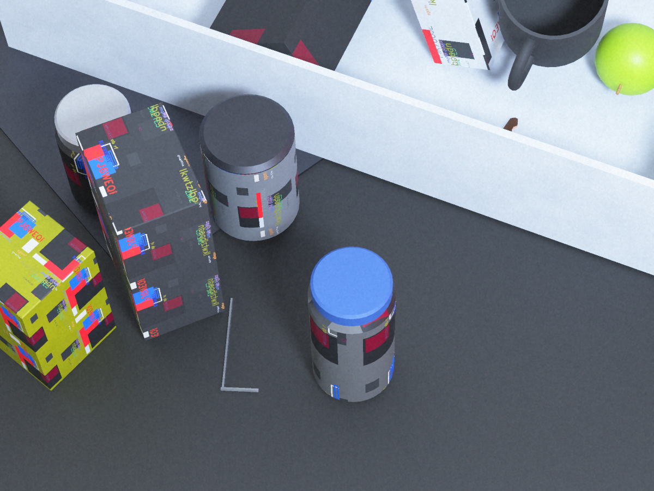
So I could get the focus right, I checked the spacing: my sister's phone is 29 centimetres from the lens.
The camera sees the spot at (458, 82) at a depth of 140 centimetres.
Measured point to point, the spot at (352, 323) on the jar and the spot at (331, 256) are 5 centimetres apart.
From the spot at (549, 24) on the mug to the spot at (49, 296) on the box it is 49 centimetres.
